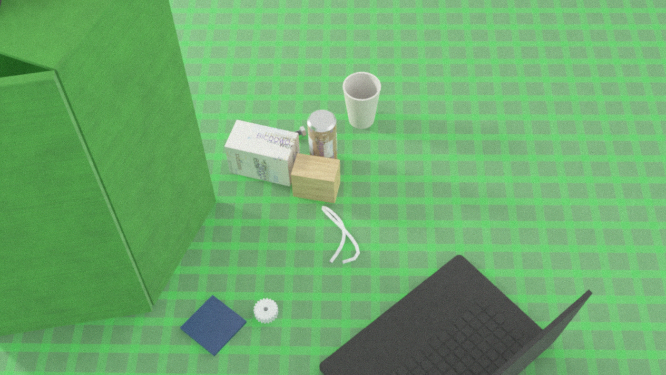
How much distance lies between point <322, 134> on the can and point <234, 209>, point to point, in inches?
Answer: My estimate is 8.8 in.
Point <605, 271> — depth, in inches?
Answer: The depth is 60.2 in.
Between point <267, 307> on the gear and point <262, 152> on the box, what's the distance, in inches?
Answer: roughly 11.5 in
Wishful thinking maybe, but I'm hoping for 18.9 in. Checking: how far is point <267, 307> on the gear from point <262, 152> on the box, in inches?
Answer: They're about 11.5 in apart.
